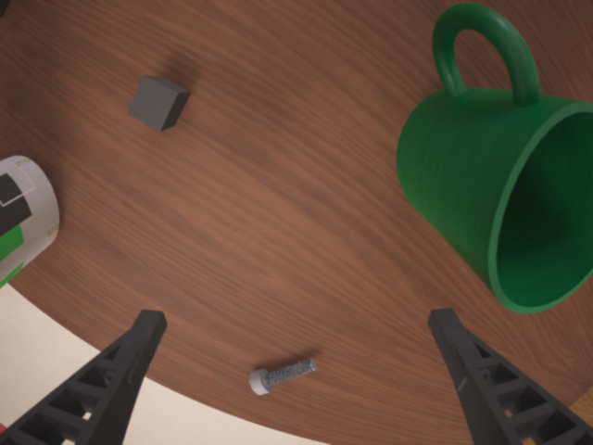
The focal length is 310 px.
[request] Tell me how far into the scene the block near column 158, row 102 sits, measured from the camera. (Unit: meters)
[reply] Roughly 0.117 m from the viewpoint.
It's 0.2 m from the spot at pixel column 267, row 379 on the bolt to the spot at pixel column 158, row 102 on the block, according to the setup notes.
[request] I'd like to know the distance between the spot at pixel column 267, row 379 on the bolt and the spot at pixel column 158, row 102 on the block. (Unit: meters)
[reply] It comes to 0.2 m.
